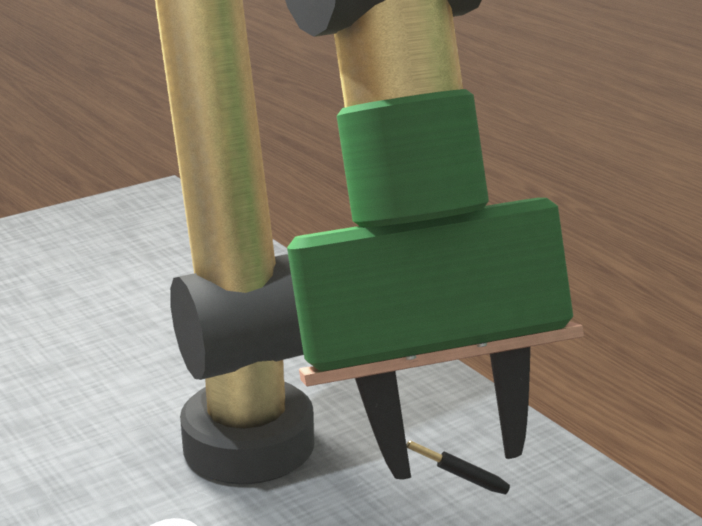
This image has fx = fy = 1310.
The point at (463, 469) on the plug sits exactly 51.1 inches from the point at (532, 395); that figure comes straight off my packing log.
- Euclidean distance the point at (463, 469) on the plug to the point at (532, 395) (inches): 51.1
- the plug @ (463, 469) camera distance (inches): 18.3
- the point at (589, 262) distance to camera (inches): 83
